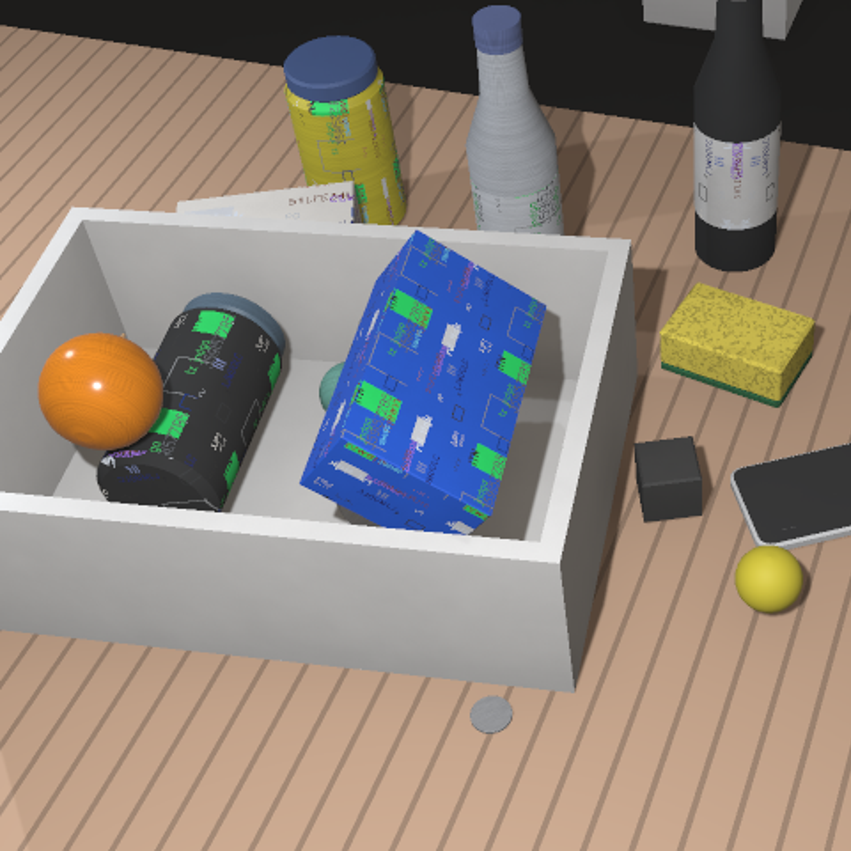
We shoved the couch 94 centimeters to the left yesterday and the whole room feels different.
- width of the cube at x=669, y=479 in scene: 3.9 centimeters.
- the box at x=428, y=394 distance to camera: 84.1 centimeters.
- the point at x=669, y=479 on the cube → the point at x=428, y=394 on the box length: 16.5 centimeters.
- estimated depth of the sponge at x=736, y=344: 99 centimeters.
